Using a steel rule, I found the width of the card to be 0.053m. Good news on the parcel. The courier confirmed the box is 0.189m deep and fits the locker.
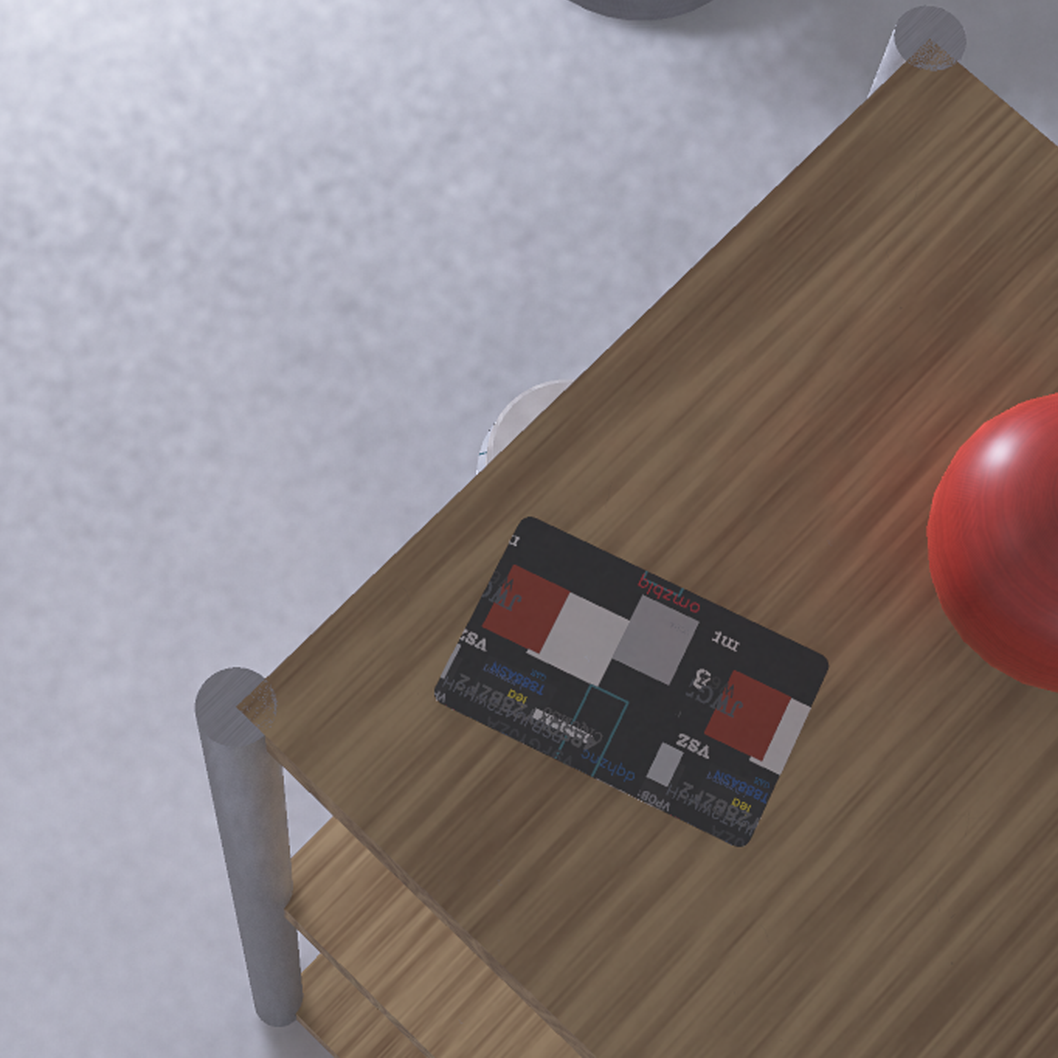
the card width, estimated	0.053m
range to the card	0.676m
